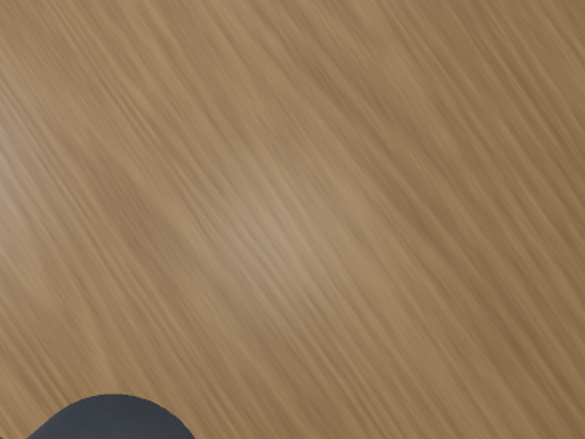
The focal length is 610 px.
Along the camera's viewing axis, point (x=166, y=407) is 21.2 centimeters out.
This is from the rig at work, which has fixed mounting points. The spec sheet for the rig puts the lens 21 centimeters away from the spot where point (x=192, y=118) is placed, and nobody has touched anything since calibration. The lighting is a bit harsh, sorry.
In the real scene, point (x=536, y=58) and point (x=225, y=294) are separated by 13.4 centimeters, point to point.
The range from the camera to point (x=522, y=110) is 20.5 centimeters.
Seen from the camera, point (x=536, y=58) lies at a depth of 20.4 centimeters.
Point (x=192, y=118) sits 21 centimeters from the camera.
